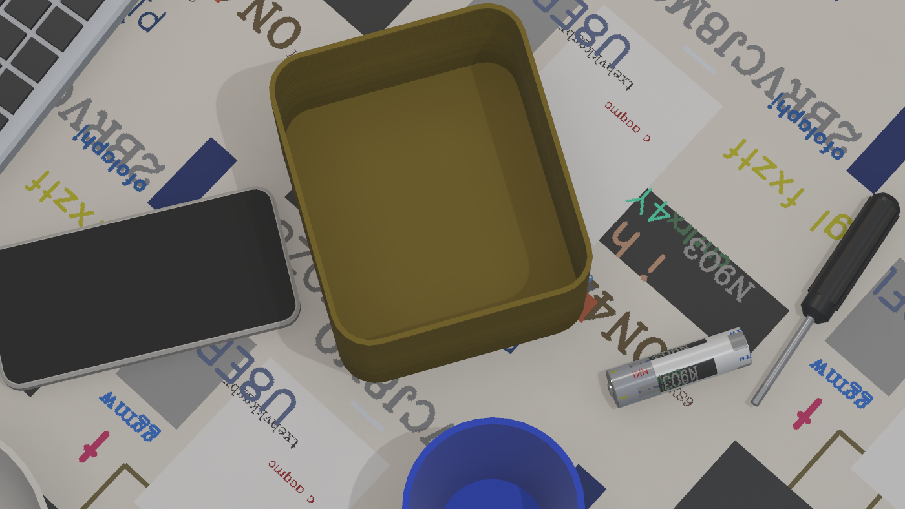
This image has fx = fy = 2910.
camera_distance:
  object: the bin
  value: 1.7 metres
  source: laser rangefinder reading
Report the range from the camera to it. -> 1.7 metres
